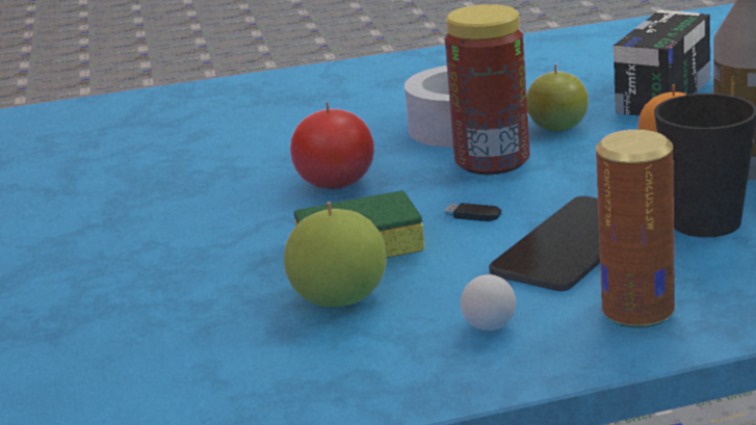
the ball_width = 1.5in.
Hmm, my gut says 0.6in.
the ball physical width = 1.5in.
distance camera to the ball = 37in.
